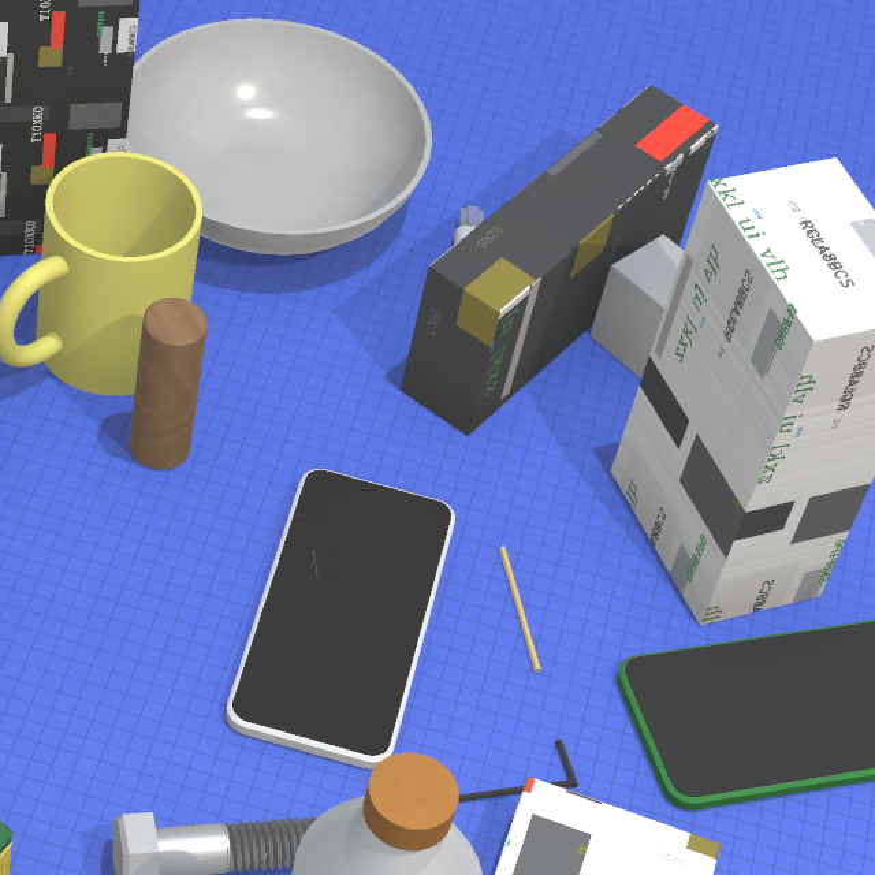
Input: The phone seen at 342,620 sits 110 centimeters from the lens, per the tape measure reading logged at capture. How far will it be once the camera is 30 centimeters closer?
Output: 80 centimeters
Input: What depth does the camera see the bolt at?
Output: 100.1 centimeters
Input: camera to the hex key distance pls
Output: 105.9 centimeters
